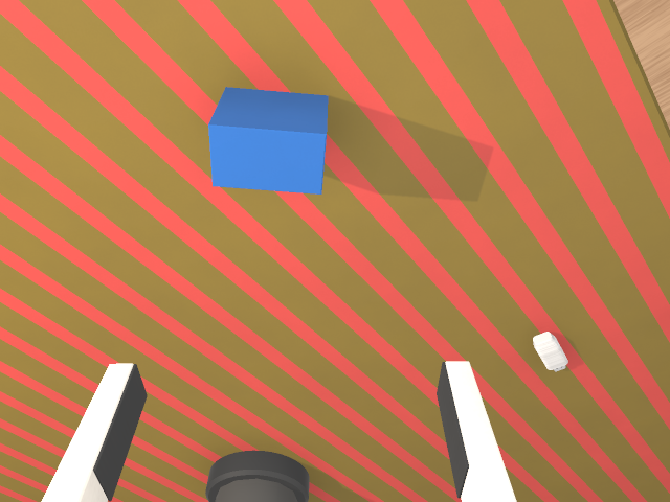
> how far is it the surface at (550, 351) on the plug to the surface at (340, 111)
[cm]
21.9
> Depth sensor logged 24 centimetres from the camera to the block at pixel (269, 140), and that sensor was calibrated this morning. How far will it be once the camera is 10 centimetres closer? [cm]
14
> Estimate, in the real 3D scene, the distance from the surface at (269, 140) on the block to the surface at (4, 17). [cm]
14.5
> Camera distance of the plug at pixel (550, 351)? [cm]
38.6
